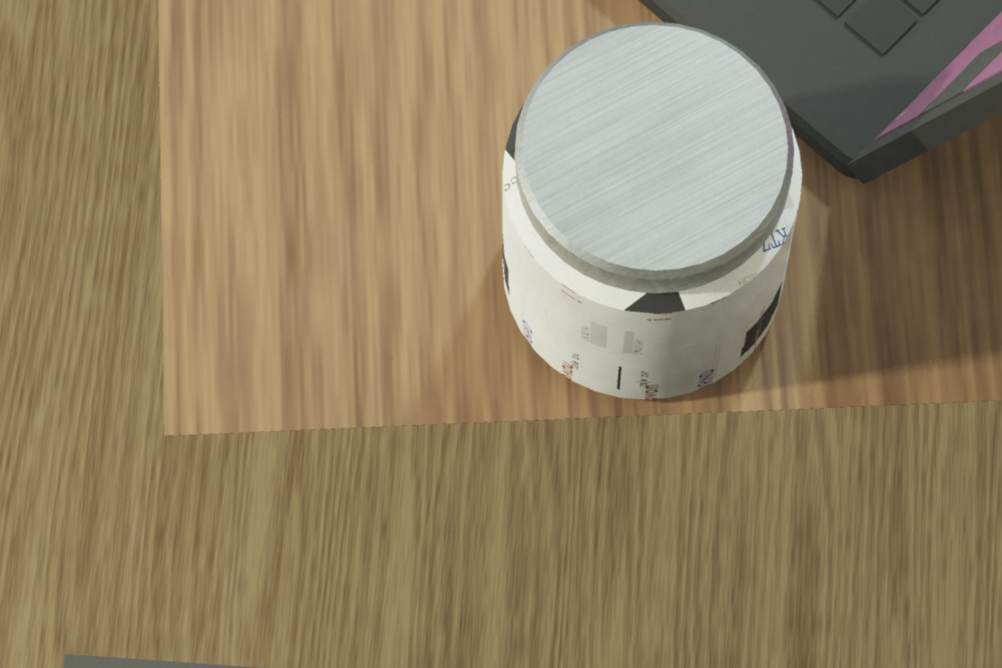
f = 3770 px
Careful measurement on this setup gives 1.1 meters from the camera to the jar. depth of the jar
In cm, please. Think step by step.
Distance from the camera ≈ 110.0 cm (your figure)
So the depth is 110.0 cm.
